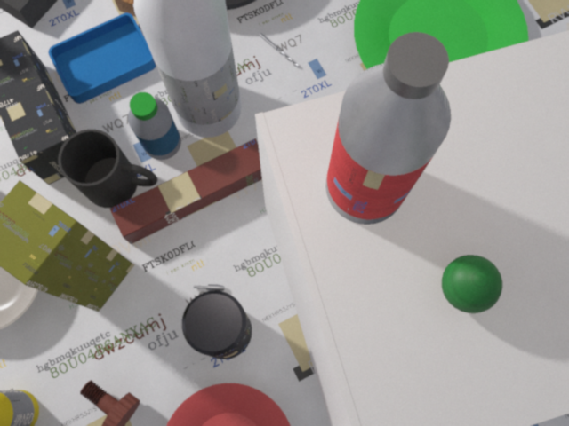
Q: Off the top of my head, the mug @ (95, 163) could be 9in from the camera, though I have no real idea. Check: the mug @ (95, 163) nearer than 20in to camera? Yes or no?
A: No.
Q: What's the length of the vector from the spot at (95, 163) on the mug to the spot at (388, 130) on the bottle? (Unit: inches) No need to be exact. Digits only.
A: 21
